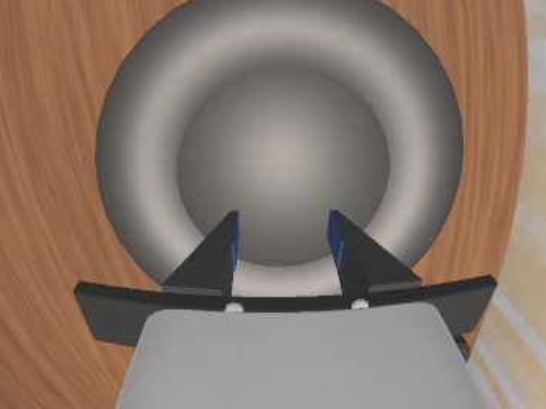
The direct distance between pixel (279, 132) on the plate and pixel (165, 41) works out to 8.3 centimetres.
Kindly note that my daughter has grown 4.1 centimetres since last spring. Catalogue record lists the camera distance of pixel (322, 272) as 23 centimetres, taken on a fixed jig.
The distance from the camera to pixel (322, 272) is 23 centimetres.
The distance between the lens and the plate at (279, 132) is 18.6 centimetres.
